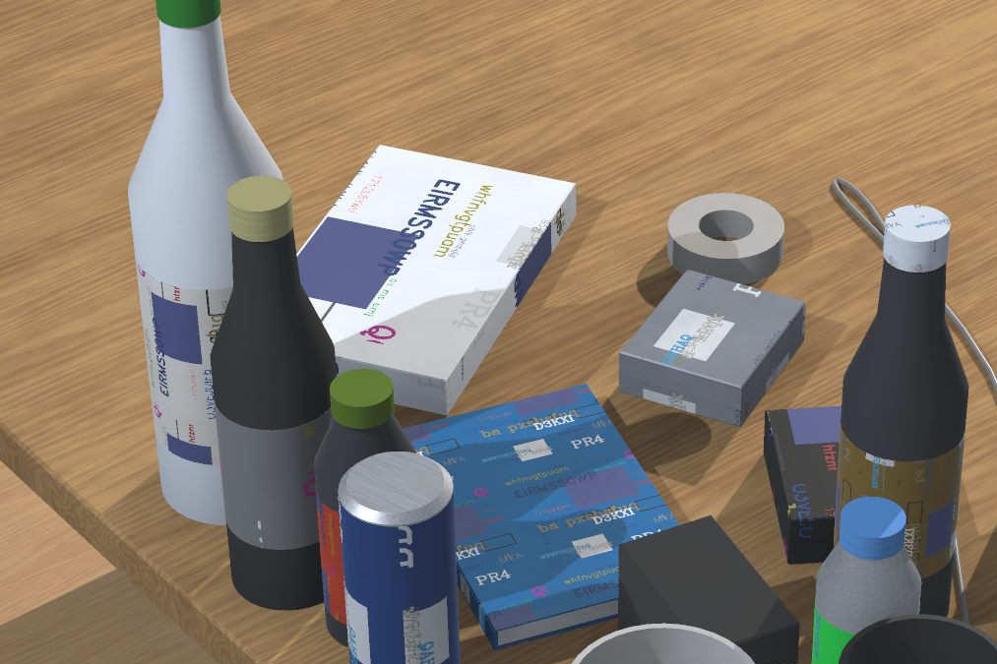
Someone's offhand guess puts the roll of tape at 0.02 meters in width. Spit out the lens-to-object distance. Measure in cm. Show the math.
True size ≈ 6.8 cm
Edge pixels: (667, 226), (783, 246)
Apparent size = sqrt((783 - 667)^2 + (246 - 226)^2) = 118 px
Focal length ≈ 3100 px
Distance from the camera = focal length * true size / apparent size = 3100 * 6.8 / 118 = 178.6 cm
